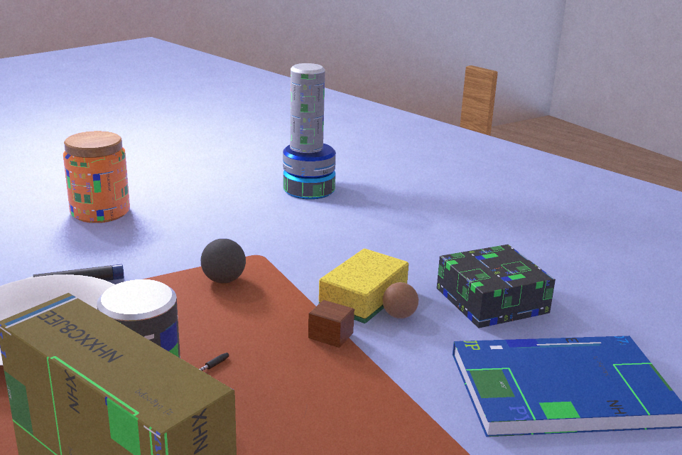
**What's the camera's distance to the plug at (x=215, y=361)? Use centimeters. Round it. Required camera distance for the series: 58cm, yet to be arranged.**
Depth: 85cm.

